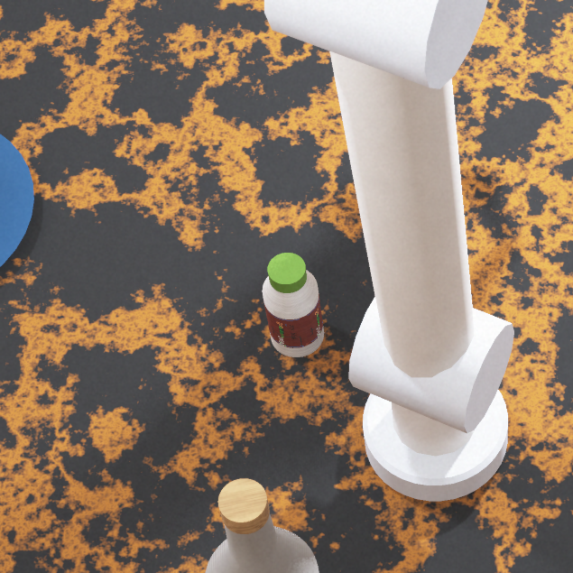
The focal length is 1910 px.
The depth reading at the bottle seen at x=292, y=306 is 151 cm.
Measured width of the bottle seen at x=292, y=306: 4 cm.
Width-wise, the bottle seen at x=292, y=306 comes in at 4 cm.
